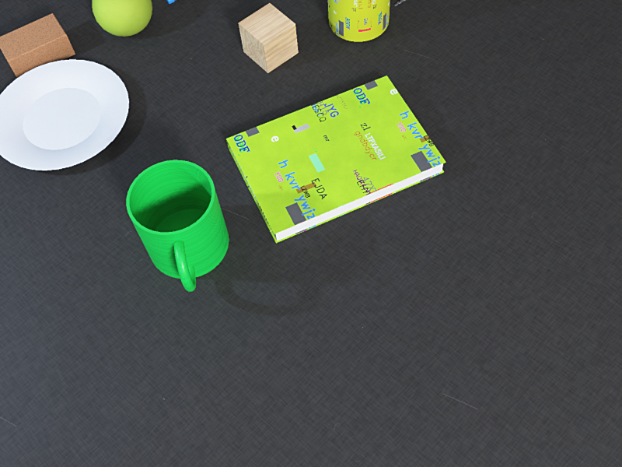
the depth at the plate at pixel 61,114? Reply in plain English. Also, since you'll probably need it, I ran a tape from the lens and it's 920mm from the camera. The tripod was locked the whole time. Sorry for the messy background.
Along the camera's viewing axis, the plate at pixel 61,114 is 920mm out.

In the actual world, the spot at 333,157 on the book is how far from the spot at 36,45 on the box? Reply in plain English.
The 3D distance between the spot at 333,157 on the book and the spot at 36,45 on the box comes to 407mm.

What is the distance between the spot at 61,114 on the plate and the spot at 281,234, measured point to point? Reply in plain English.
The segment joining the spot at 61,114 on the plate and the spot at 281,234 has a length of 328mm.

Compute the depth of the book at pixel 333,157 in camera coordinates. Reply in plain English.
The book at pixel 333,157 sits 846mm from the camera.

